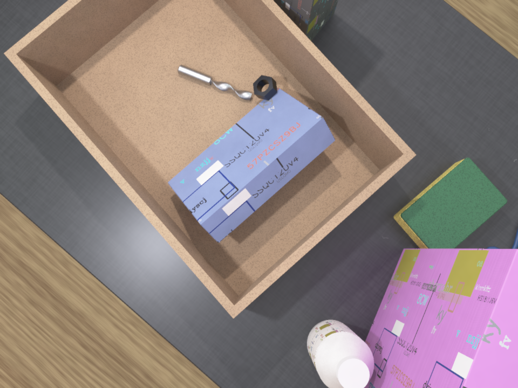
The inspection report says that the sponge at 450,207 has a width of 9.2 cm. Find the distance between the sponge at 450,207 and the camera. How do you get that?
Real span = 9.2 cm (your figure)
Edges: (429, 185), (471, 233)
Apparent span = sqrt((471 - 429)^2 + (233 - 185)^2) = 64 px
Focal length: about 540 px
Depth = focal length * real span / apparent span = 540 * 9.2 / 64 = 77.6 cm
